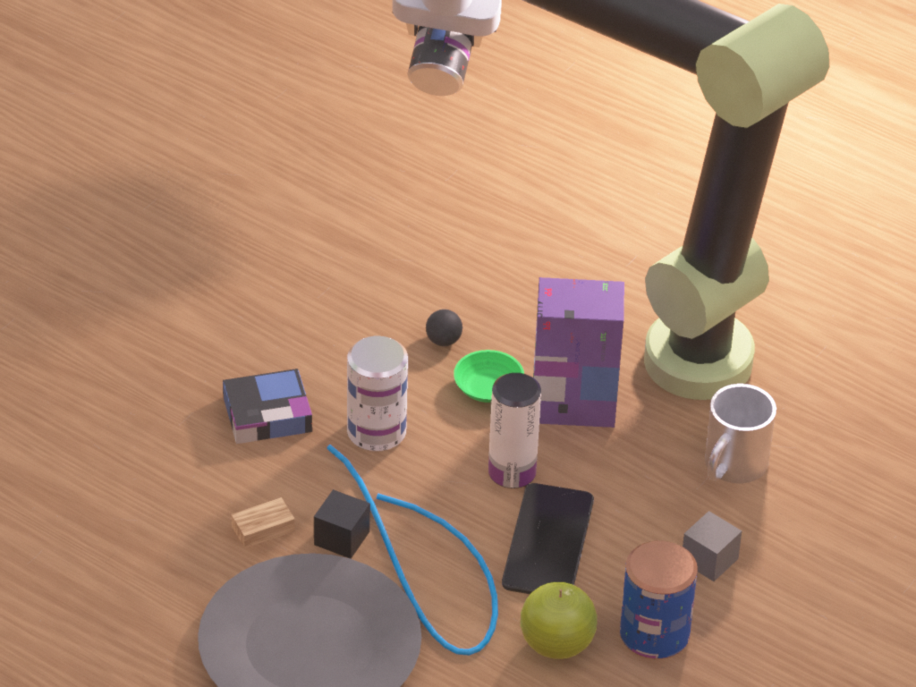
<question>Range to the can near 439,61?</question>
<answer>374 cm.</answer>
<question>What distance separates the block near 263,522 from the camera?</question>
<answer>350 cm.</answer>
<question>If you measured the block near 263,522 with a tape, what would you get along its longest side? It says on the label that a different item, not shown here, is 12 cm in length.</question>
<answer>6 cm.</answer>
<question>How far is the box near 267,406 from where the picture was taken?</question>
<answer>361 cm.</answer>
